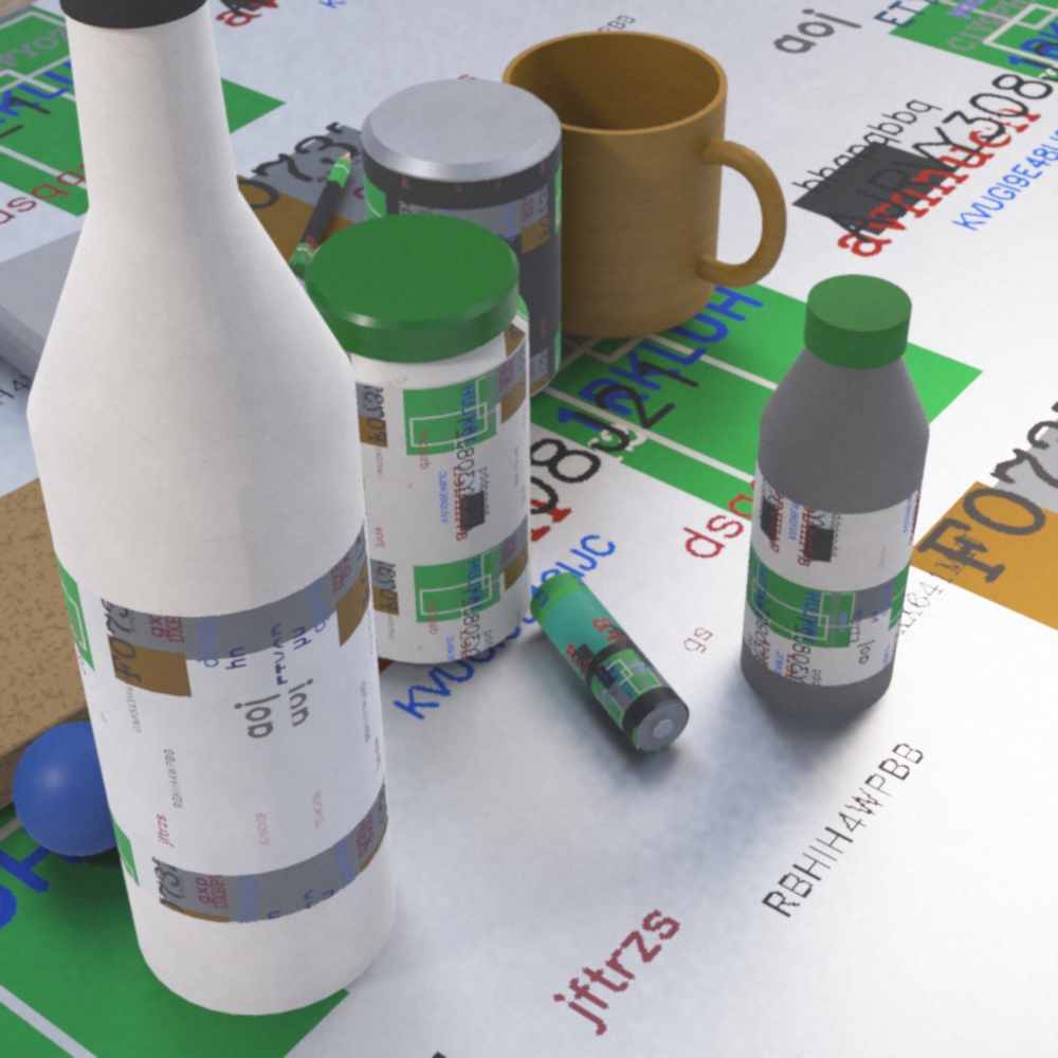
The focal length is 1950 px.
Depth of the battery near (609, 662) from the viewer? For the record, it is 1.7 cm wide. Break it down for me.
True size = 1.7 cm (your figure)
Edges: (584, 681), (632, 641)
Size in the image = √((632 − 584)² + (681 − 641)²) = 62 px
Distance = focal length × true size ÷ size in the image = 1950 × 1.7 ÷ 62 = 53.5 cm
